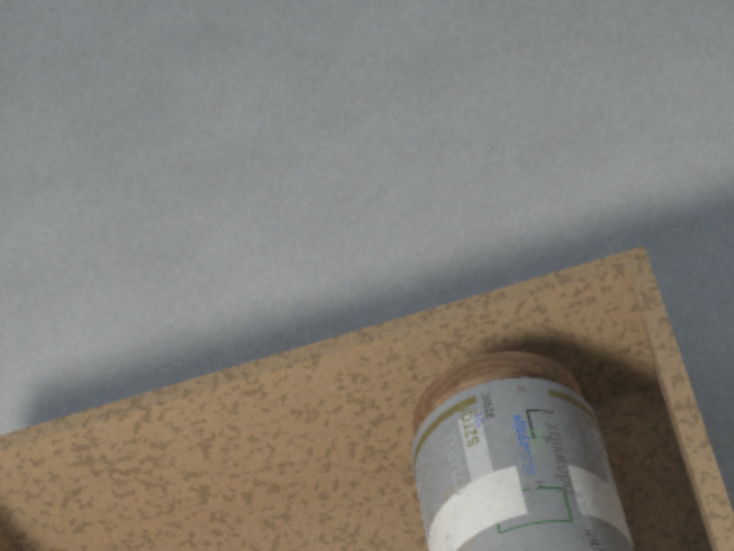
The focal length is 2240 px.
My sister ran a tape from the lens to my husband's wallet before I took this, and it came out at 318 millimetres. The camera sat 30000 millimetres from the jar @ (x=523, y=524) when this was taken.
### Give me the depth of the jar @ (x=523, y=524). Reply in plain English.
Roughly 809 millimetres. The 30000 millimetres figure must have the wrong number or unit.

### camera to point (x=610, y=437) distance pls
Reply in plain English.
It's about 928 millimetres away.

